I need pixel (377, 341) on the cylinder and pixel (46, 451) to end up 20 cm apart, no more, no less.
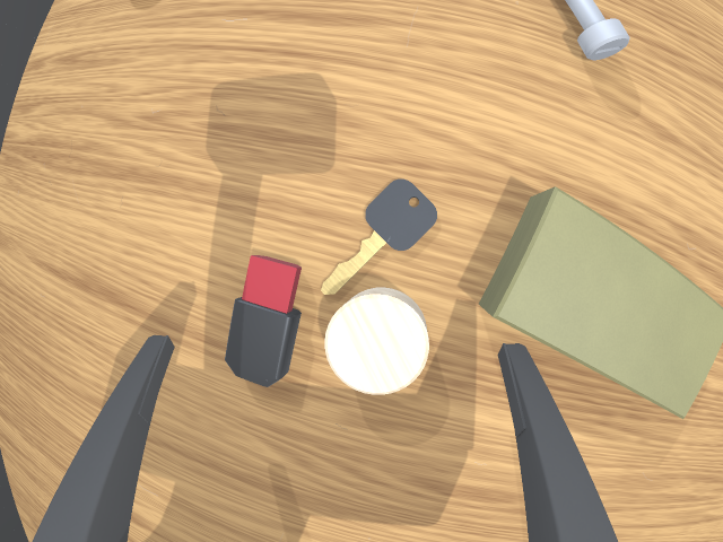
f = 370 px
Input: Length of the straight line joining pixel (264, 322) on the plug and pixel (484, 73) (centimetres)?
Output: 13.3 cm
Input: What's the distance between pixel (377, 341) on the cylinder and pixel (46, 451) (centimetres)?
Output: 27.6 cm
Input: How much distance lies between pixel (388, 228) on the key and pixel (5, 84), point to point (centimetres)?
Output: 56.3 cm
